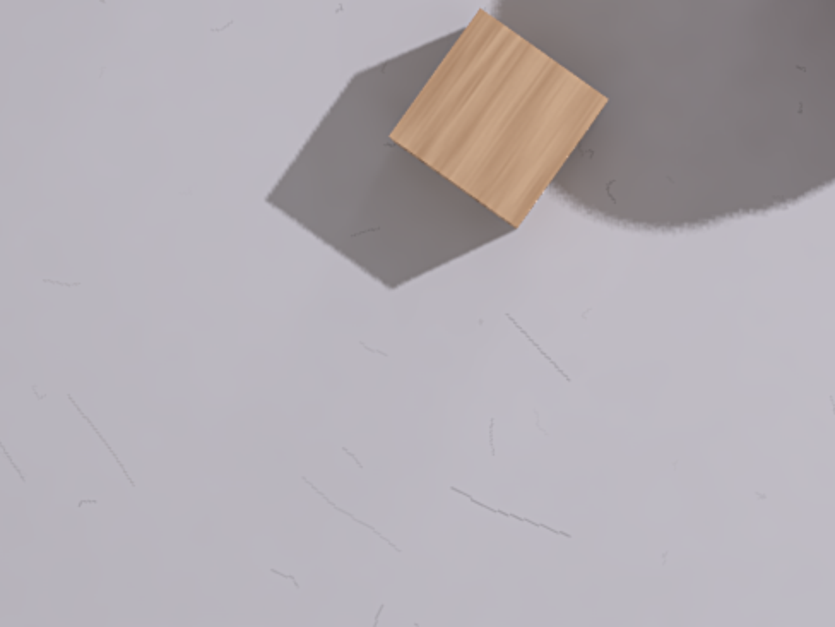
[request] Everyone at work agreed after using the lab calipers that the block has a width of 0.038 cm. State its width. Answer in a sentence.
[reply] That 0.038 cm doesn't fit this picture. I'd estimate 0.038 meters.
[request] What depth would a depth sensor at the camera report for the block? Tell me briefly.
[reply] Close to 0.774 meters.
